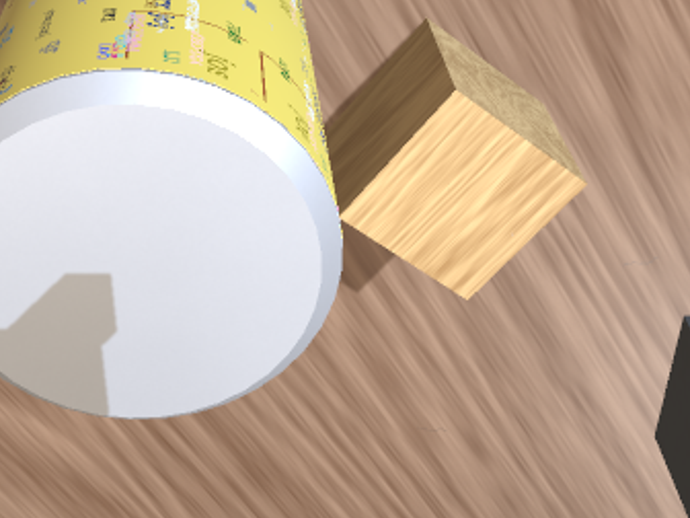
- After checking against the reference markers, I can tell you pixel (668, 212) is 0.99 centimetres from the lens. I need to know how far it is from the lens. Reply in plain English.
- Roughly 33.6 centimetres. The 0.99 centimetres figure must have the wrong number or unit.
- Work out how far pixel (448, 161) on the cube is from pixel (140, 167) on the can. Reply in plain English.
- Around 10.2 centimetres, point to point.
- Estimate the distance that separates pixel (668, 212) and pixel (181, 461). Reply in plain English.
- Around 16.9 centimetres.
